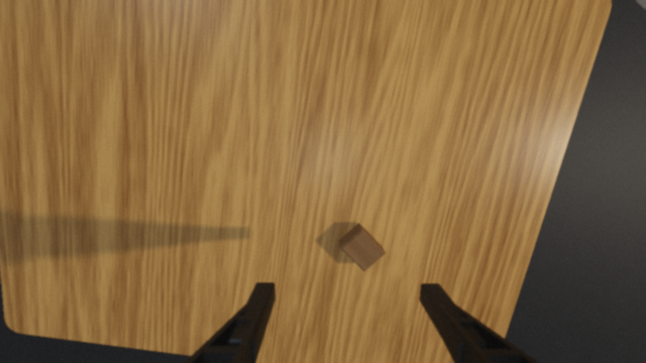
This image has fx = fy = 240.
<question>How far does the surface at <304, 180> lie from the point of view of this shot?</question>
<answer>16.4 centimetres.</answer>
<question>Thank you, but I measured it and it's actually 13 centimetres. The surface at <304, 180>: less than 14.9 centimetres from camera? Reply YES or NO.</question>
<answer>YES.</answer>
